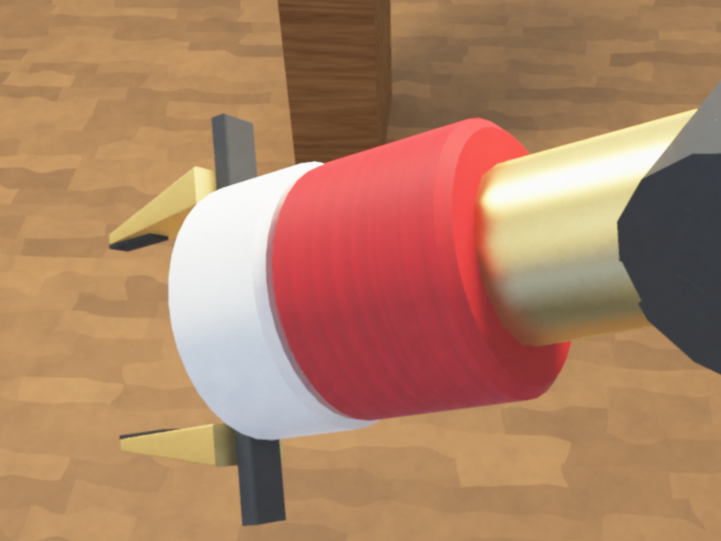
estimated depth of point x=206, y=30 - 242.7 cm
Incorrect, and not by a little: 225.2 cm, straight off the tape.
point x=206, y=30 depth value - 225.2 cm
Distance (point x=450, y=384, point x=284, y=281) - 4.4 cm
